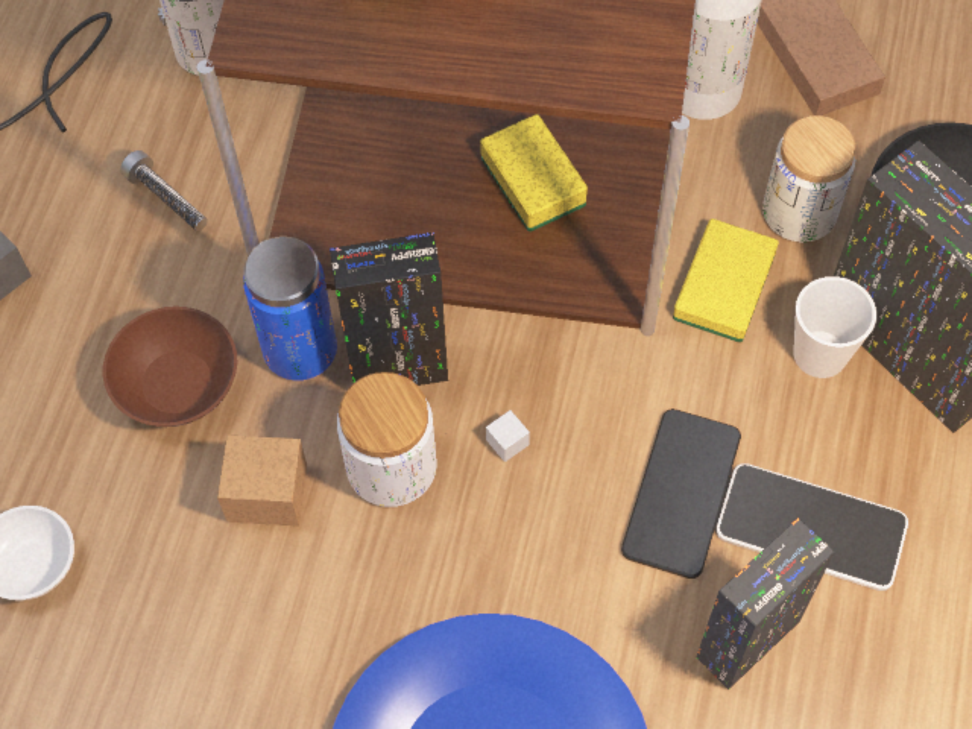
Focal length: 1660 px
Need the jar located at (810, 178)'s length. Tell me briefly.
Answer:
It measures roughly 0.12m.
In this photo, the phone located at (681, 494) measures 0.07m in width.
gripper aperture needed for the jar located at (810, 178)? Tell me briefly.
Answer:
0.07m wide.
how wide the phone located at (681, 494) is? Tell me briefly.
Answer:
0.07m
